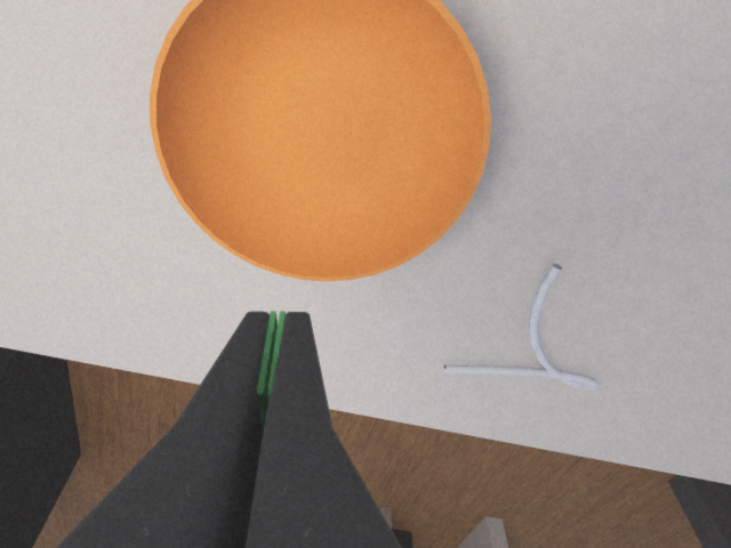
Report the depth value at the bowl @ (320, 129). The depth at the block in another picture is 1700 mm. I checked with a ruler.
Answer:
258 mm
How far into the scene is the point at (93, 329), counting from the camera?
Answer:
356 mm
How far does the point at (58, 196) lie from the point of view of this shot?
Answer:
287 mm
